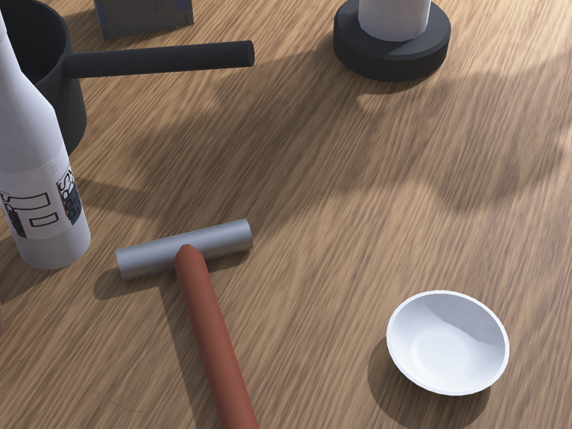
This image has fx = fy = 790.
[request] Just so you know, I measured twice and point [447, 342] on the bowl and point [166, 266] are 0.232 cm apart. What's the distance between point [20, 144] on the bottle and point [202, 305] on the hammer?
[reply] 0.177 metres
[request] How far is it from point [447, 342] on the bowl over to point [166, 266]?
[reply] I think there's been a mix-up: it looks like 0.232 metres, not 0.232 cm.
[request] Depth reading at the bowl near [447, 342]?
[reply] 0.61 metres
